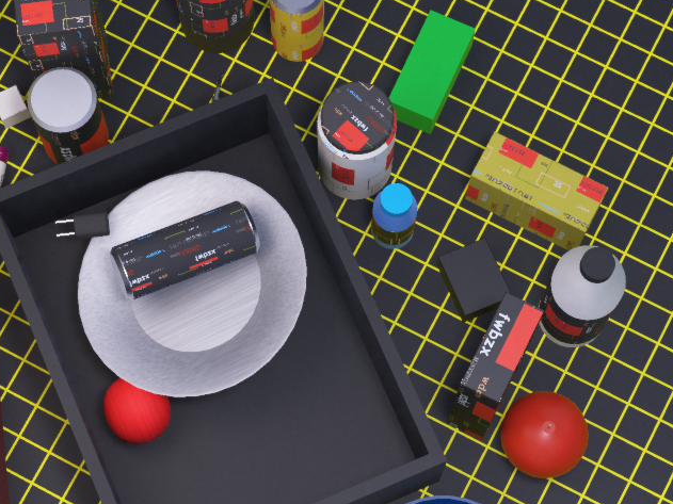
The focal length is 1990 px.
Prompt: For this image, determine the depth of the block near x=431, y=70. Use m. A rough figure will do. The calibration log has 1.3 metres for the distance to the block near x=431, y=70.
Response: Depth: 1.3 metres.

